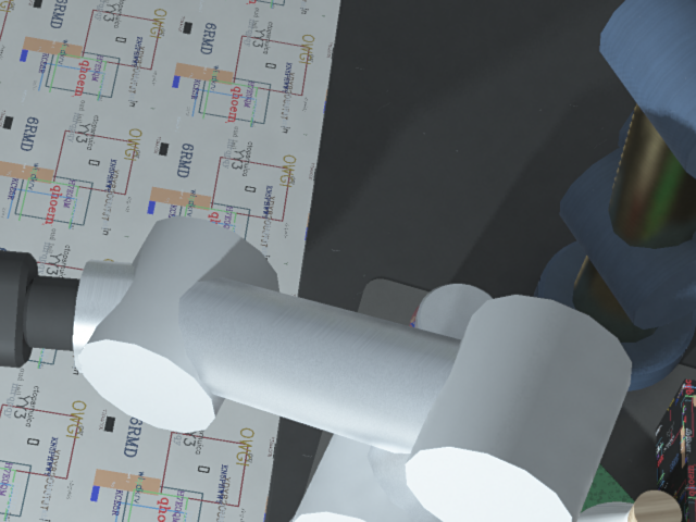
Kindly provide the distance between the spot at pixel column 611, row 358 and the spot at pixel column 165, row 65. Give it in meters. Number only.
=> 1.52
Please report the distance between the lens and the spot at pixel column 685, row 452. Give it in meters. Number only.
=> 1.55
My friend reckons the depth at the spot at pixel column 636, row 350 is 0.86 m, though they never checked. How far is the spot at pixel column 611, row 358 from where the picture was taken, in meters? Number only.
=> 1.24
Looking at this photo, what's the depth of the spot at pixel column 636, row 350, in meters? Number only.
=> 1.64
